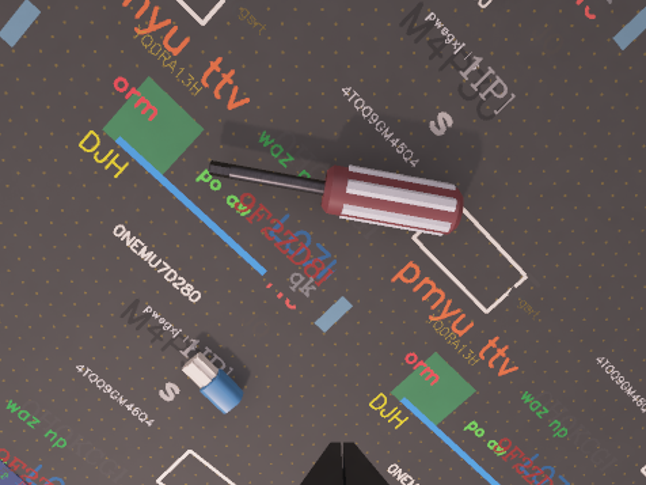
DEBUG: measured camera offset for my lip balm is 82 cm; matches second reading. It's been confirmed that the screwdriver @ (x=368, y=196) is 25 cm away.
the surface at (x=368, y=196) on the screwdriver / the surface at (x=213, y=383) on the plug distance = 13 cm
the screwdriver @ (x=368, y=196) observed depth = 25 cm
